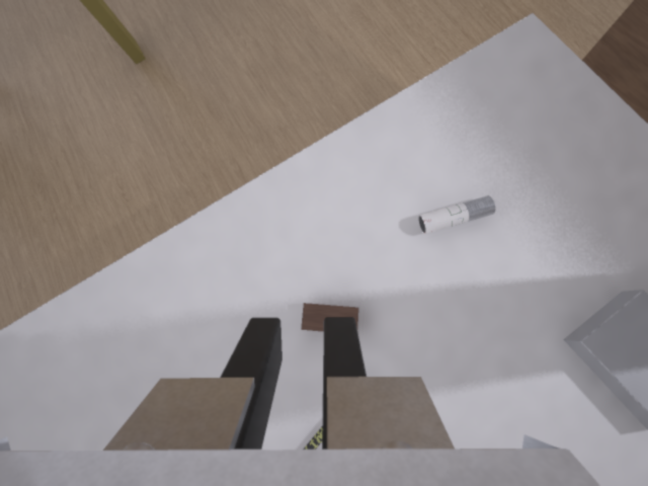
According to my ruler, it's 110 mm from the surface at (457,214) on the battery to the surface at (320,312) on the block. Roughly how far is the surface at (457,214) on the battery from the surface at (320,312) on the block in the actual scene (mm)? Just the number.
110

